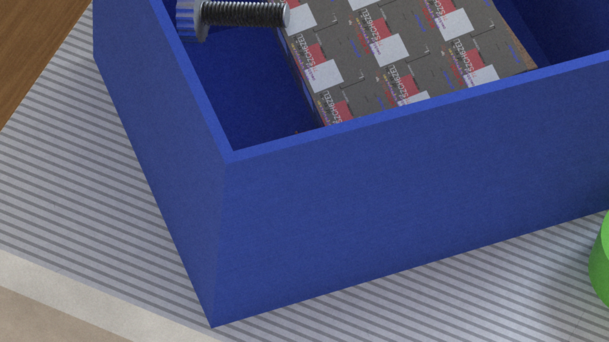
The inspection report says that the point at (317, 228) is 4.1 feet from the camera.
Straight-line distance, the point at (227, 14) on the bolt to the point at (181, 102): 0.3 feet.
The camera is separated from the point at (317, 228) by 4.1 feet.
